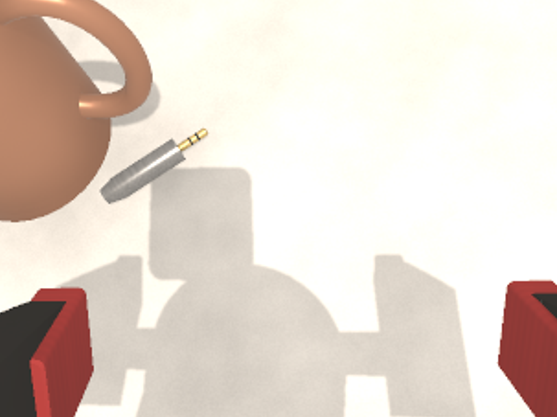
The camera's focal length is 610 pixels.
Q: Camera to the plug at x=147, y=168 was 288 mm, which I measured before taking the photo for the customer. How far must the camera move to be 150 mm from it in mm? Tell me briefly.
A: Going by the figure you gave, it's 138 mm.
